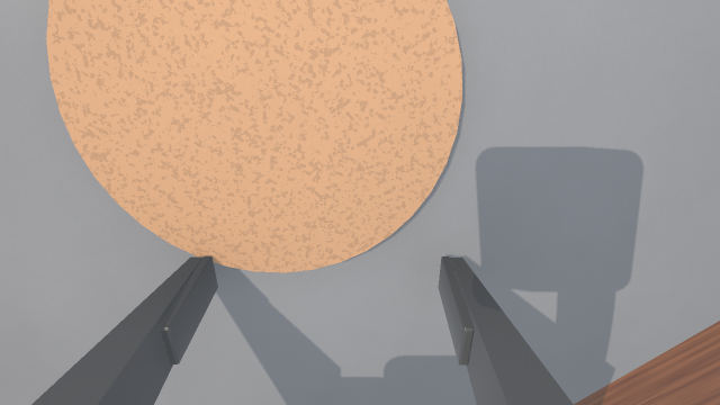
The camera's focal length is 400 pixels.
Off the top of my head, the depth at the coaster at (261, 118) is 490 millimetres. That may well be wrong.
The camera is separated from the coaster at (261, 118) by 95 millimetres.
